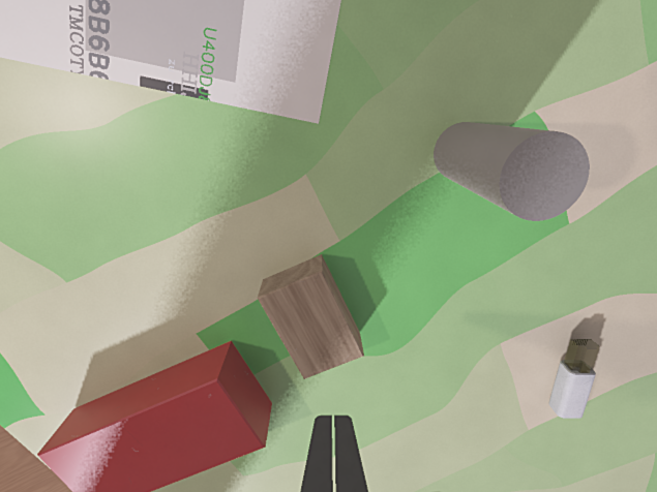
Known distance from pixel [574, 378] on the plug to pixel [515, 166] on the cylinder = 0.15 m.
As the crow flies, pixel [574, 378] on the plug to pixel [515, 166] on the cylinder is 0.15 m.
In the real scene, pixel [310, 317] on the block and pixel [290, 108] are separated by 0.092 m, point to point.
